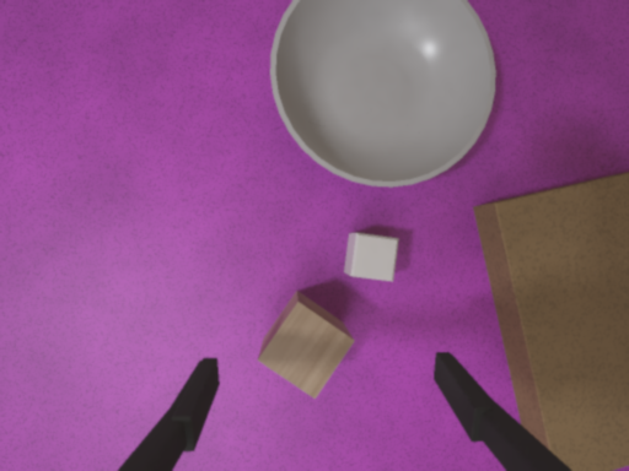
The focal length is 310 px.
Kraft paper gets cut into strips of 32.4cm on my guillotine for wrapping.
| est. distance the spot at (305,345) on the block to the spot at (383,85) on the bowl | 17.5cm |
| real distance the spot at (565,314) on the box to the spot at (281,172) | 20.3cm |
